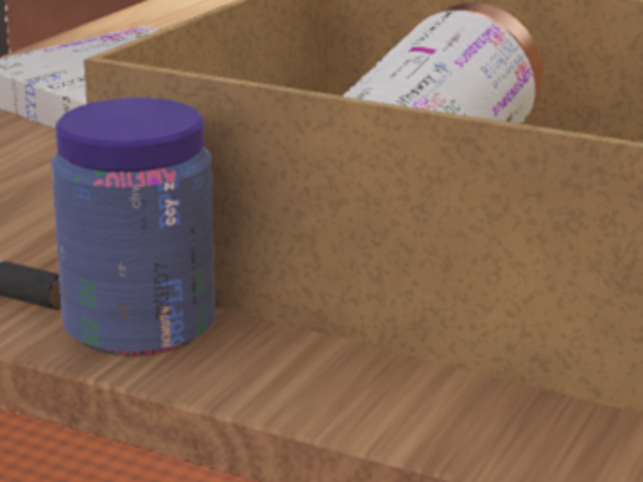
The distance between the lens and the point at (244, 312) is 69 centimetres.
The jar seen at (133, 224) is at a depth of 62 centimetres.
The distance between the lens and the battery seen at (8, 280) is 70 centimetres.
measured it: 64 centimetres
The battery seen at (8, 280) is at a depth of 64 centimetres.
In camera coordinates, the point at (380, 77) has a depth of 65 centimetres.
